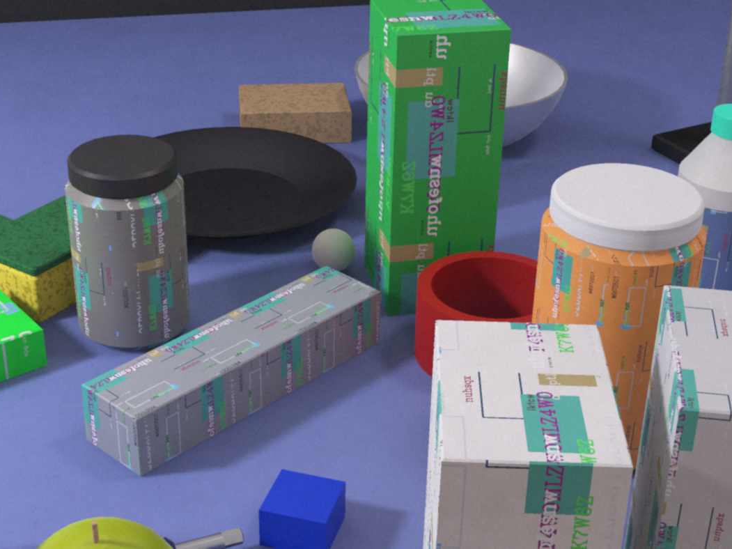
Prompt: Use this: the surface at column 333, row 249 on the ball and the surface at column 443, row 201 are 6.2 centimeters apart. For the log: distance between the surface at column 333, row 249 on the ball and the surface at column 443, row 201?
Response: 6.2 centimeters.

